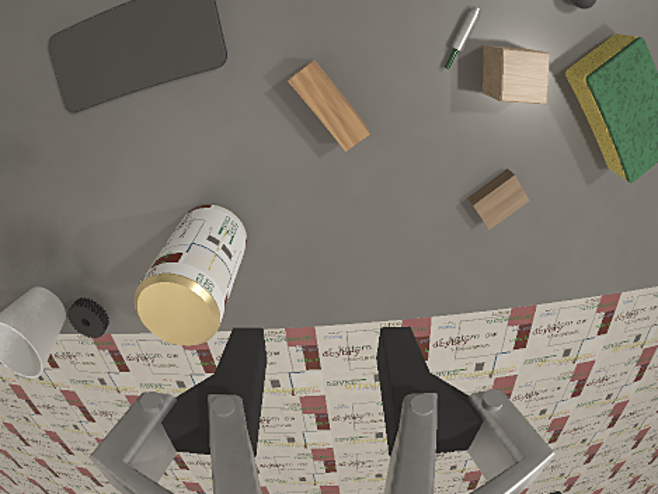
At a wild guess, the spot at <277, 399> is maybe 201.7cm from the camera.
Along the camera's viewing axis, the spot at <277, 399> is 156.6cm out.
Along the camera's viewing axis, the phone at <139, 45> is 28.2cm out.
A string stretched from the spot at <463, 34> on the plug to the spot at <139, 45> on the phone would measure 25.9cm.
